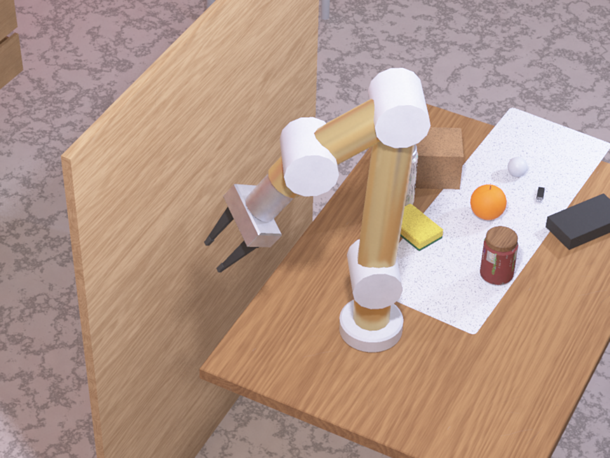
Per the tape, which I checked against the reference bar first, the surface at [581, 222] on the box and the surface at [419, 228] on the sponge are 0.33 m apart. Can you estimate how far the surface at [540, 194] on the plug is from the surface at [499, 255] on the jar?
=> Roughly 0.3 m.
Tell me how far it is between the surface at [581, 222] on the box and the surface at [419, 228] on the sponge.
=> 0.33 m.
